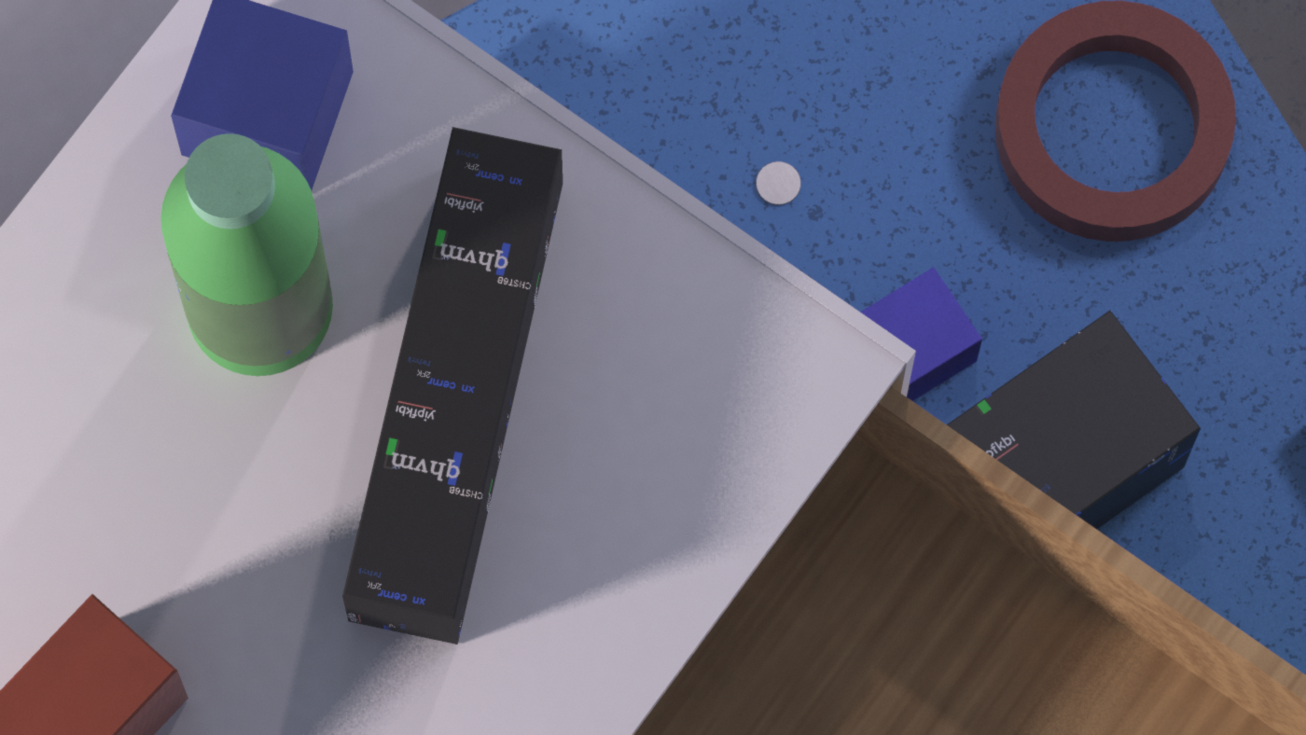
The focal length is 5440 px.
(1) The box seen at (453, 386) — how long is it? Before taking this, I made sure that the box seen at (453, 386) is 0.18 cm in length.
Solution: It looks closer to 0.18m, so I'd double-check that 0.18 cm.
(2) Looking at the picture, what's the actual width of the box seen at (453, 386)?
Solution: Close to 0.04m.
